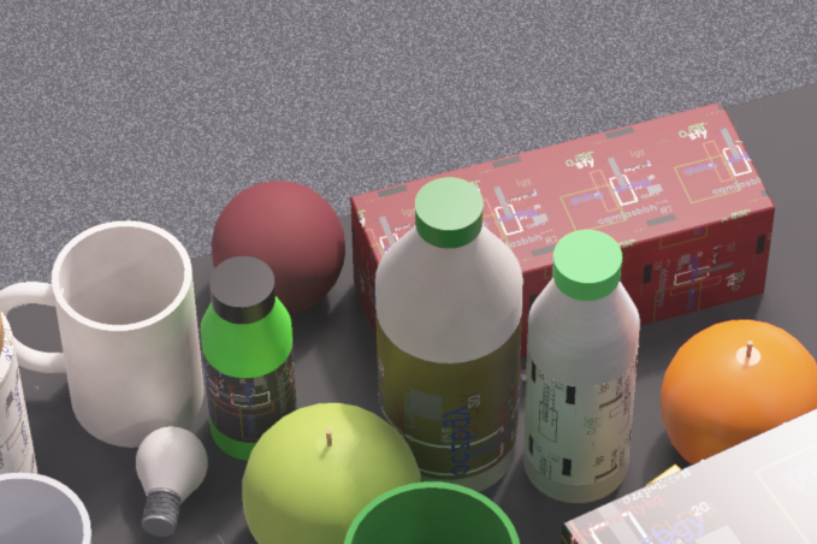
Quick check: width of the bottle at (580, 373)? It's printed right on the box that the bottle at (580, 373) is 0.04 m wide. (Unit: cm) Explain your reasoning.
Actual span = 4.0 cm, as given
There's nothing to calculate: the width is 4.0 cm.
